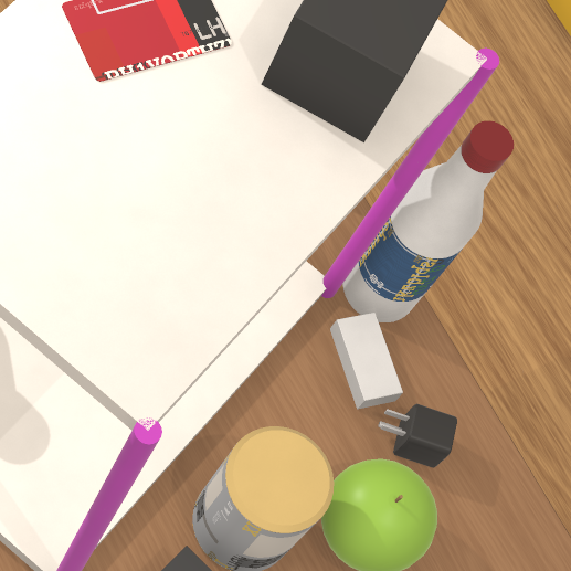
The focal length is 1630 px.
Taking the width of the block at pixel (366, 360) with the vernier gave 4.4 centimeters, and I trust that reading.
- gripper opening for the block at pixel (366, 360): 4.4 centimeters
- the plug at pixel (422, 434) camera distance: 148.4 centimeters
